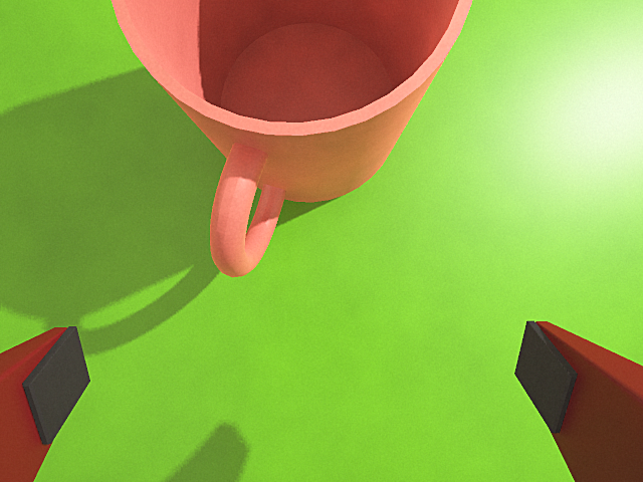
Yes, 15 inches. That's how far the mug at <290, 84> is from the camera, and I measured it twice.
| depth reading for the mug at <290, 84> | 15 inches |
